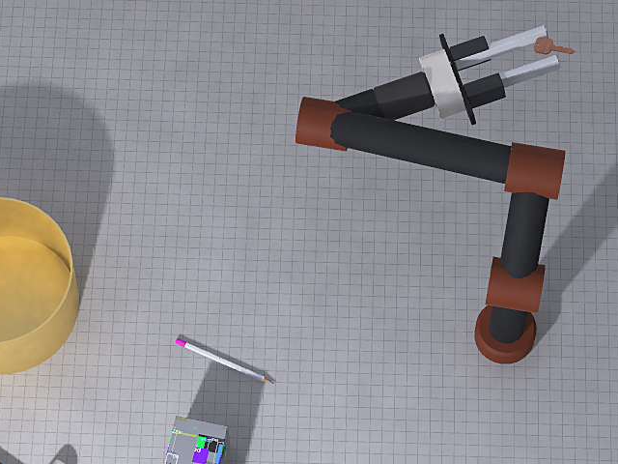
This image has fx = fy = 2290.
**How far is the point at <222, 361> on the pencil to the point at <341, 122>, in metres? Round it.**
0.4

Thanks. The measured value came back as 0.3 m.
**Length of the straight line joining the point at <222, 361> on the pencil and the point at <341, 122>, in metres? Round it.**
0.3

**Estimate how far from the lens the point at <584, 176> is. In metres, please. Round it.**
2.6

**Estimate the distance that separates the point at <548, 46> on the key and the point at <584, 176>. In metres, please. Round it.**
0.2

